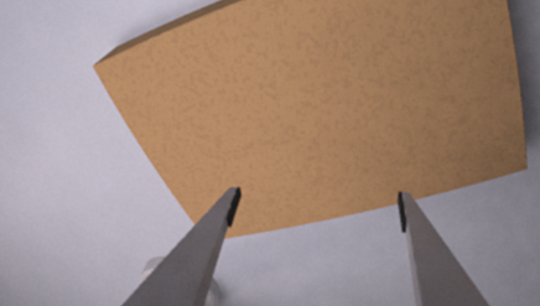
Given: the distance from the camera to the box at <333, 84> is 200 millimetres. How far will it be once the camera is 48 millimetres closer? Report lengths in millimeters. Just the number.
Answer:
152
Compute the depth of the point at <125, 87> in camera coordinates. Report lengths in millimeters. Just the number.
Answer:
224
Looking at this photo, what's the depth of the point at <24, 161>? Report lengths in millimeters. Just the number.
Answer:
332
